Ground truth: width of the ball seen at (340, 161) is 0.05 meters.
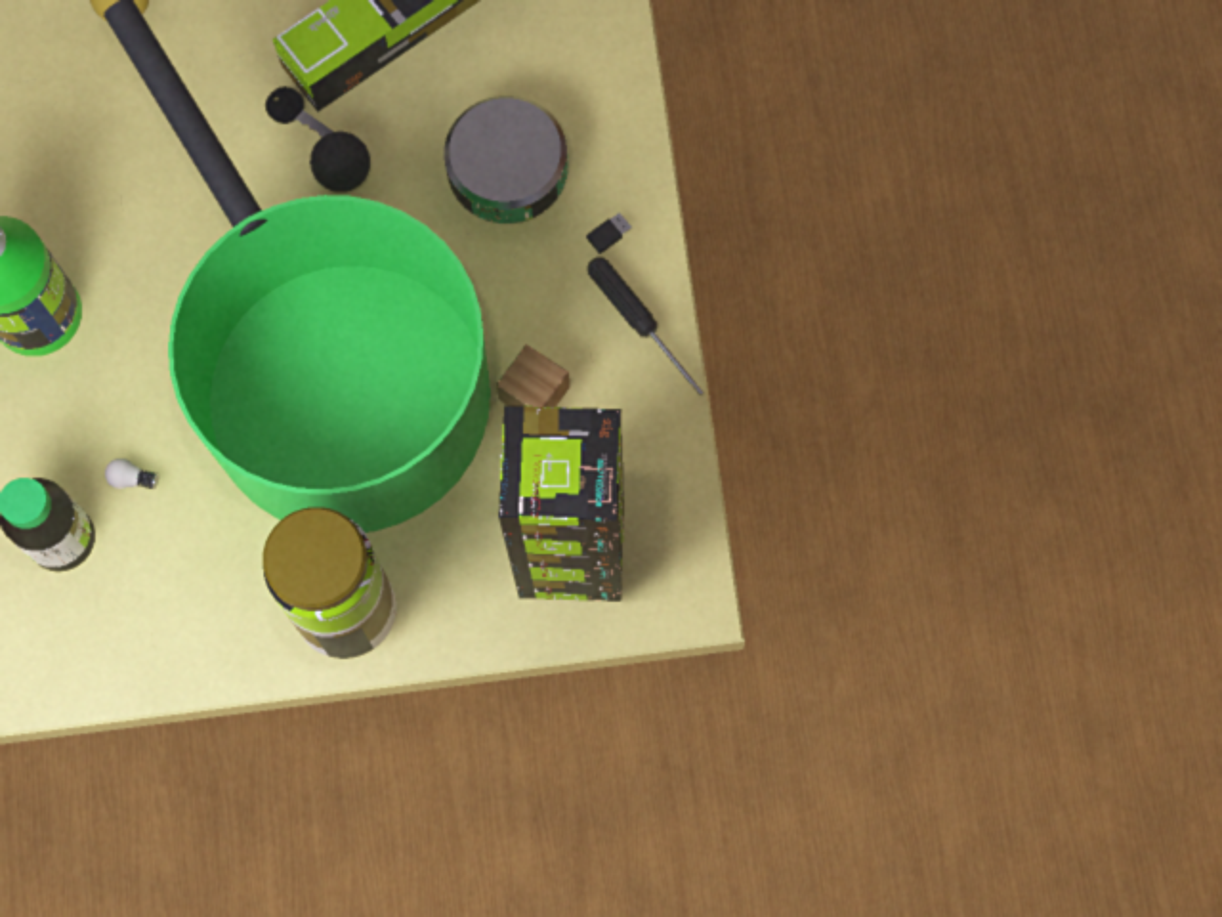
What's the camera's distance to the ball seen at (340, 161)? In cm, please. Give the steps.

Real size ≈ 5.0 cm (given)
Edge pixels: (319, 140), (361, 182)
Apparent size = √((361 - 319)² + (182 - 140)²) = 59 px
Focal length ≈ 2230 px
Distance = focal length × real size / apparent size = 2230 × 5.0 / 59 = 189.0 cm
